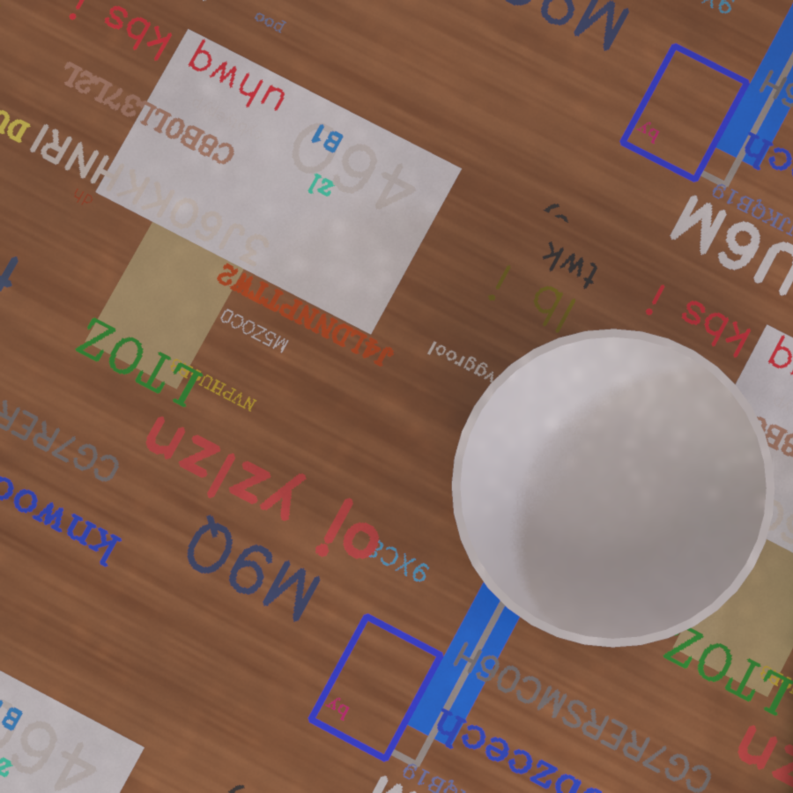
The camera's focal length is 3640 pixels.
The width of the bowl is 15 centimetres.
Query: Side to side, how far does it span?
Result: 15 centimetres
